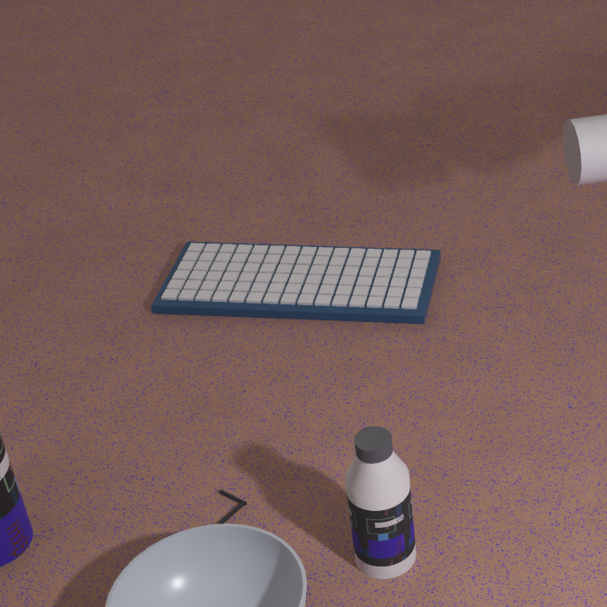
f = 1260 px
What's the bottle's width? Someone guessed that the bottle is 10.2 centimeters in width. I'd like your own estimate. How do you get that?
Distance ~ 101.5 cm
Opposite edges: (348, 506), (411, 499)
Size in pixels = sqrt((411 - 348)**2 + (506 - 499)**2) = 63 px
Physical size = distance * size in pixels / focal length = 101.5 * 63 / 1260 = 5.1 cm
